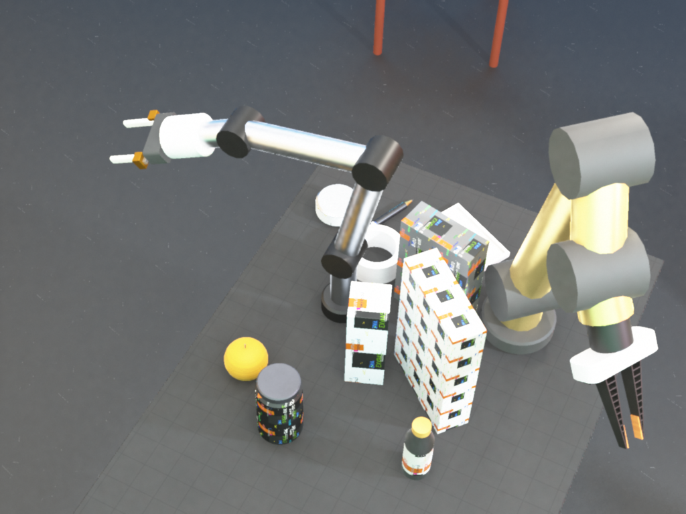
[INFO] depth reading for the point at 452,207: 2.28 meters
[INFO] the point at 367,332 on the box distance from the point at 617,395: 0.42 meters
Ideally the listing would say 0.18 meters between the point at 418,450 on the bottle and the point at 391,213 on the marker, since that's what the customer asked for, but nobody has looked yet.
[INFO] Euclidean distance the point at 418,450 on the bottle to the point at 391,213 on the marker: 0.57 meters
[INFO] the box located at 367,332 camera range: 1.91 meters
